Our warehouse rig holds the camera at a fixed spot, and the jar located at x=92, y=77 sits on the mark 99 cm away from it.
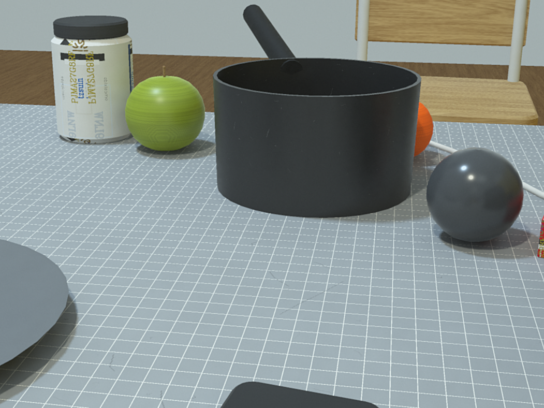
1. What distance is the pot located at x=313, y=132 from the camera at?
76 cm
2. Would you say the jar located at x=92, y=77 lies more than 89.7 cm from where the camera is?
yes
